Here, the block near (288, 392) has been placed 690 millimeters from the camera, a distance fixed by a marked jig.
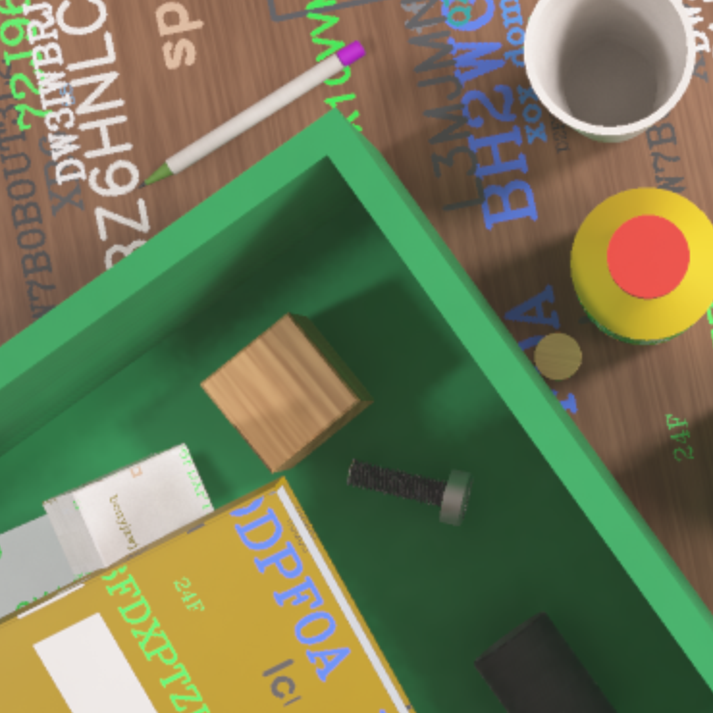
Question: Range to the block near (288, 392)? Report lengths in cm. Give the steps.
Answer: Depth ~ 69.0 cm (as stated)
Answer: 69.0 cm
